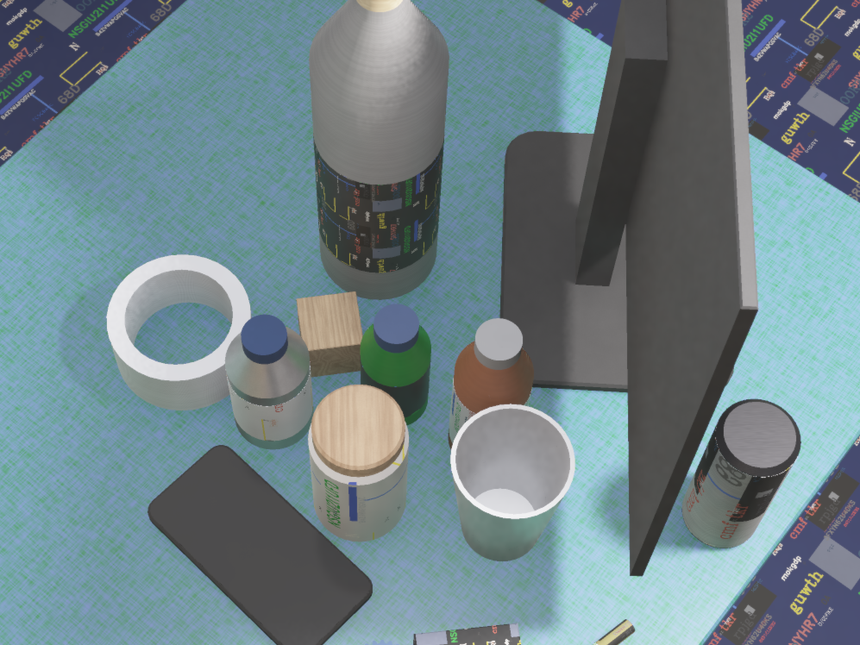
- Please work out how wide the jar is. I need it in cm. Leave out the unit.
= 6.1
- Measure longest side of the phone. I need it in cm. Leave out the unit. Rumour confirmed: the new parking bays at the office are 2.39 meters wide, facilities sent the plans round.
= 15.5
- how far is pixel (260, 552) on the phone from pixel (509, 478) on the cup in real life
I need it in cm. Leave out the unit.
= 17.7
